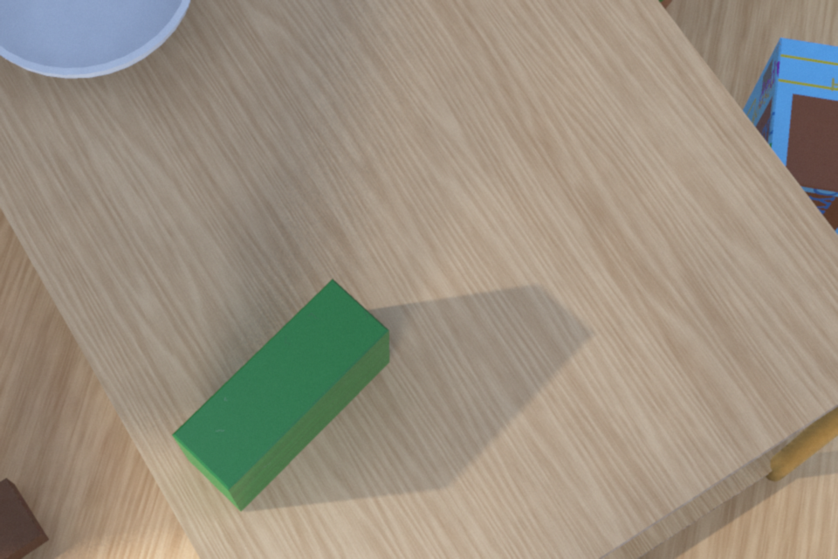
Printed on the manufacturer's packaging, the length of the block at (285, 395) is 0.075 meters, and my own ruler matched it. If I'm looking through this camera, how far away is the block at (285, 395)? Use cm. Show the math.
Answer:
Physical size ≈ 7.5 cm (your figure)
Edges: (204, 475), (368, 311)
Size in pixels = √((368 − 204)² + (475 − 311)²) = 232 px
Focal length ≈ 1420 px
Distance from the camera = focal length × physical size / size in pixels = 1420 × 7.5 / 232 = 45.9 cm
